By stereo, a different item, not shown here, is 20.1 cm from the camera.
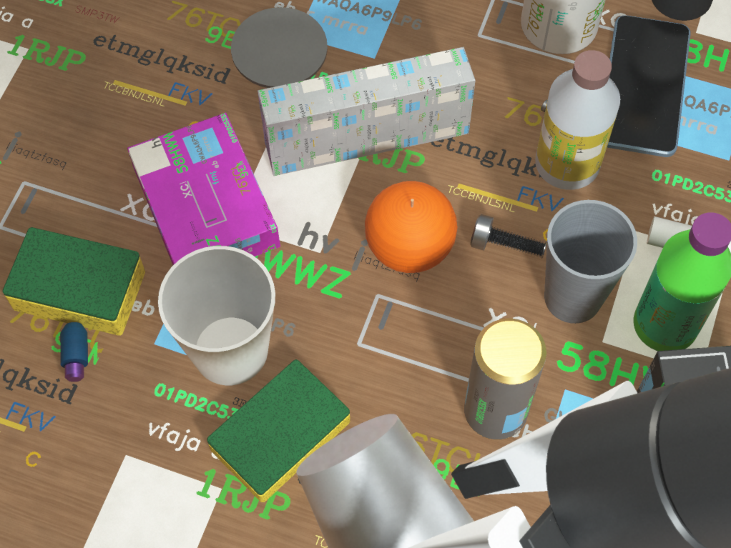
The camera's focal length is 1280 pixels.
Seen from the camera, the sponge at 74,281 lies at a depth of 108.4 cm.
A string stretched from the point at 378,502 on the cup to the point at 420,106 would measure 56.2 cm.
